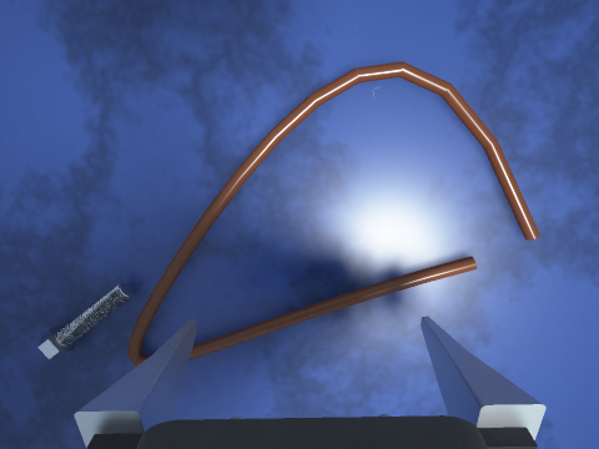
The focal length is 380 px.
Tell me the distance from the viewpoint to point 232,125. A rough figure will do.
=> ~16 centimetres
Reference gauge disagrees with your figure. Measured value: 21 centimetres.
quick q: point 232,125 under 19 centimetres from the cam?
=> no
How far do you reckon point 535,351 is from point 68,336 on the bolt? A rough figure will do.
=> ~28 centimetres
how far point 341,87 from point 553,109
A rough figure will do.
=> ~11 centimetres
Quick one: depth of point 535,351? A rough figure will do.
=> ~22 centimetres
